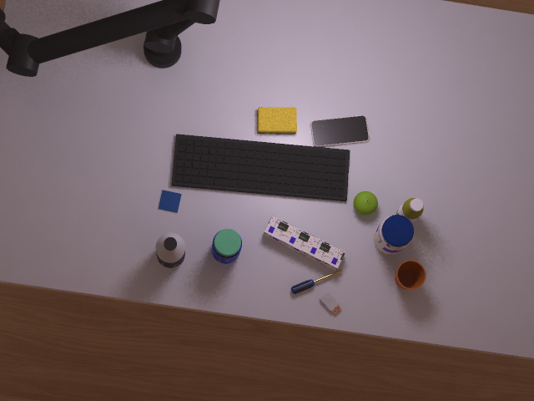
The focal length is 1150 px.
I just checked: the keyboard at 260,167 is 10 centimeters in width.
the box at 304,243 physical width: 4 centimeters.
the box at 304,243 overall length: 15 centimeters.
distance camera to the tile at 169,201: 219 centimeters.
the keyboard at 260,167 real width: 10 centimeters.
